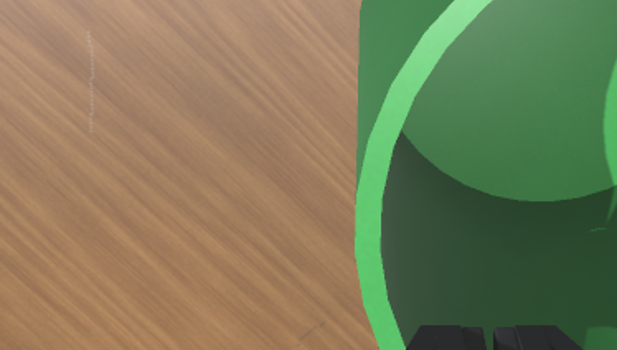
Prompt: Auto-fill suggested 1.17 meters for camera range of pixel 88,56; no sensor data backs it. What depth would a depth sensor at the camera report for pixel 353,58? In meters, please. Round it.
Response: Close to 0.23 meters.

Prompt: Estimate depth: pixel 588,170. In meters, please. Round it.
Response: Around 0.23 meters.

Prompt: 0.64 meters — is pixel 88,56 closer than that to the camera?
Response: yes

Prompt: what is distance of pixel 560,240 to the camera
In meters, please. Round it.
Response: 0.21 meters from the camera.

